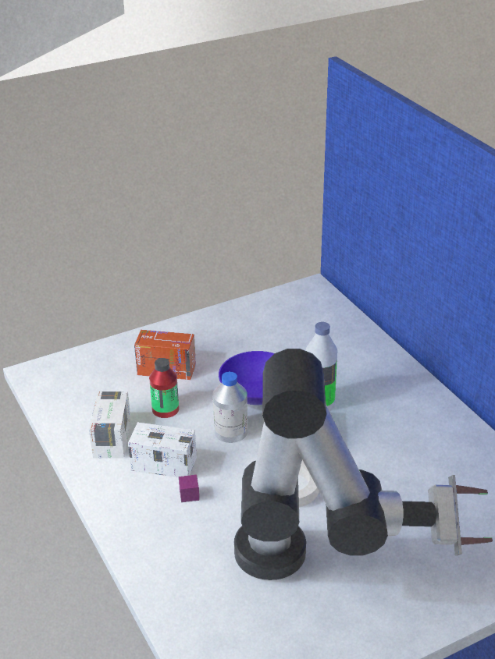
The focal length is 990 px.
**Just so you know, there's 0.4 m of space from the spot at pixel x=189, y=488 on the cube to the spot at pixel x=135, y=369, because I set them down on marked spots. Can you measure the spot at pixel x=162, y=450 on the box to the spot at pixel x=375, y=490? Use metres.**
0.4 m

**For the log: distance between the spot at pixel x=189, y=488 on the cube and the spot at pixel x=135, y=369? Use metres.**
0.4 m

